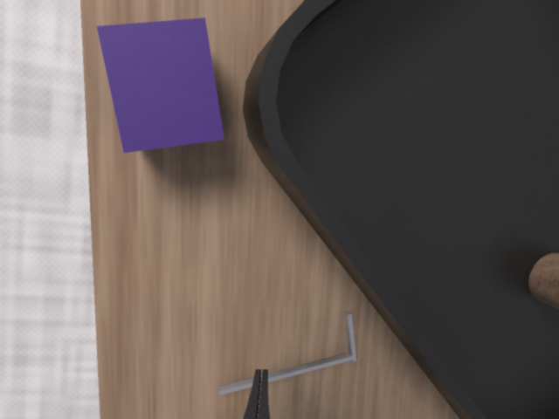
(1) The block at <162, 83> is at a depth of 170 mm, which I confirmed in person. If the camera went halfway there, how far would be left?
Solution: That would be 85 mm.
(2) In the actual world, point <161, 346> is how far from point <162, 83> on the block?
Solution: I get 162 mm.
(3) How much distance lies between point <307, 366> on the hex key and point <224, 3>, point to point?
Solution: It comes to 232 mm.
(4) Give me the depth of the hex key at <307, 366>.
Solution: The camera is 263 mm from the hex key at <307, 366>.
